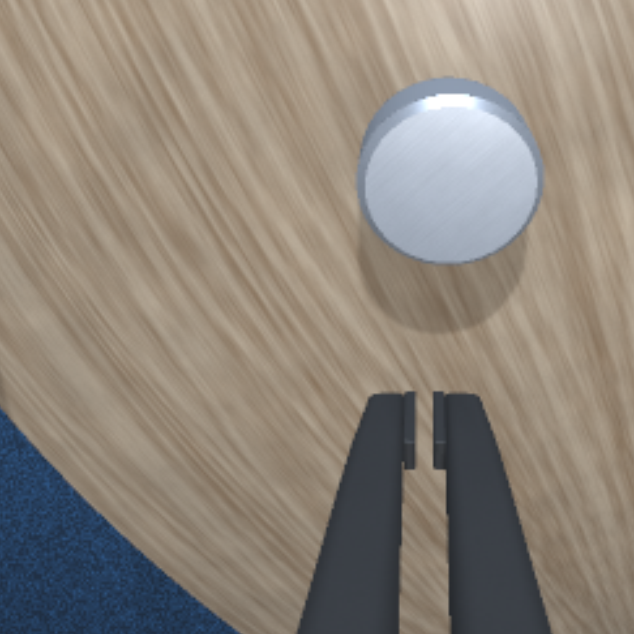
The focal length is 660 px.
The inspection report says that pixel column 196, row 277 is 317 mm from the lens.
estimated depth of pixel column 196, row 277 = 317 mm.
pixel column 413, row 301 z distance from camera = 310 mm.
